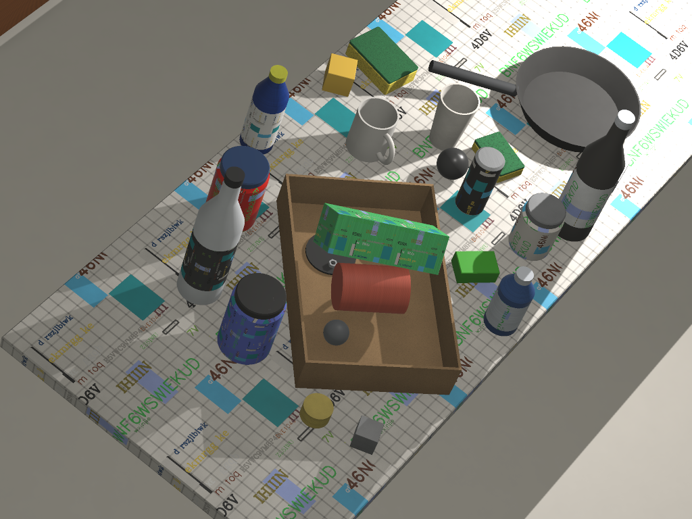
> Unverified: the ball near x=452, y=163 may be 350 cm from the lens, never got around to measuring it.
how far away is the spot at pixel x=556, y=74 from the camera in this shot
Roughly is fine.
414 cm
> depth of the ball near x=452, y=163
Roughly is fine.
389 cm
